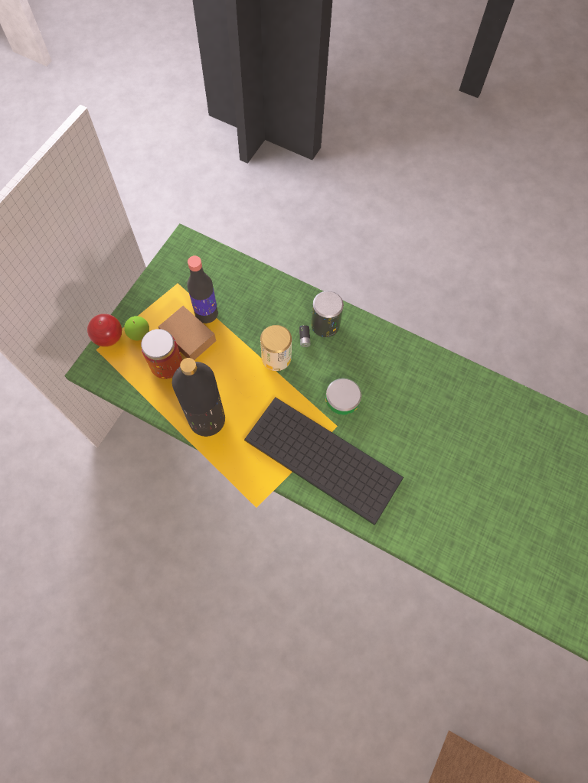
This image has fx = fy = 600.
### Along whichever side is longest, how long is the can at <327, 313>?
~0.12 m

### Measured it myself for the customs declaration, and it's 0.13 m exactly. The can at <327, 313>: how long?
0.13 m

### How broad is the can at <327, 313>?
~0.08 m

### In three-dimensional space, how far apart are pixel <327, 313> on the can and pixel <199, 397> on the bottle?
~0.44 m

